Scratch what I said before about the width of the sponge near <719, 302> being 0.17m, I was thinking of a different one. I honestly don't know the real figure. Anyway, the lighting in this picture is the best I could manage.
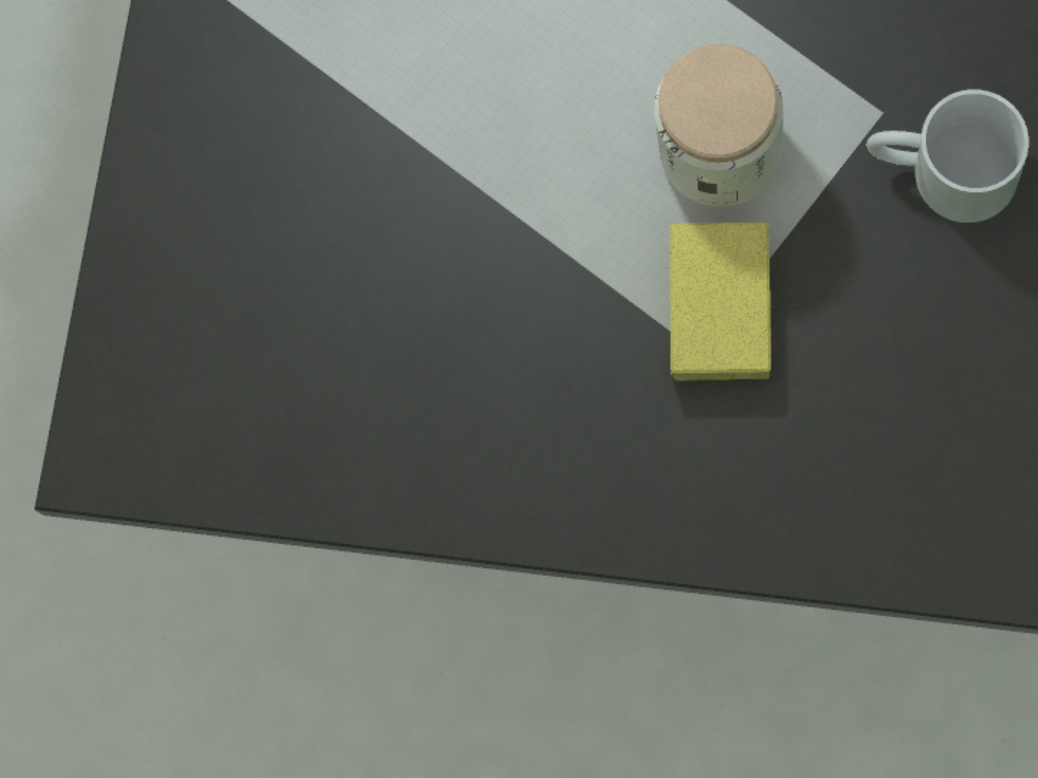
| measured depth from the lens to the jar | 1.89m. |
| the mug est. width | 0.09m. |
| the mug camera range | 2.01m. |
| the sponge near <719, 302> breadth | 0.07m. |
